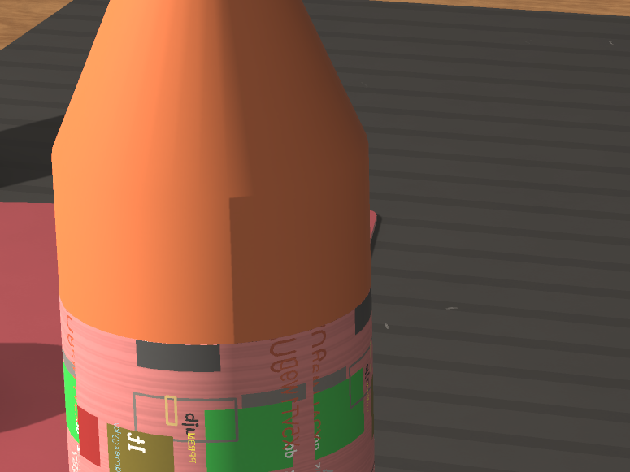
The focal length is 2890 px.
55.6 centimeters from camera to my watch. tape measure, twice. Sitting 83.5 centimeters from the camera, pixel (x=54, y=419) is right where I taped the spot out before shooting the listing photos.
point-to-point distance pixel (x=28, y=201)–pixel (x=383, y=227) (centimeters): 12.9
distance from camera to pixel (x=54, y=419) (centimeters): 83.5
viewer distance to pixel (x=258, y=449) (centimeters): 56.6
